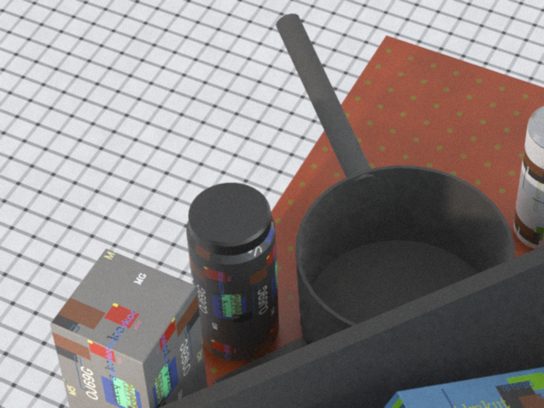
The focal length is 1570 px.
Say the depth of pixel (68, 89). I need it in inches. around 98.5 inches
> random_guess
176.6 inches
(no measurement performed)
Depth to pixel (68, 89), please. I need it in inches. around 98.5 inches
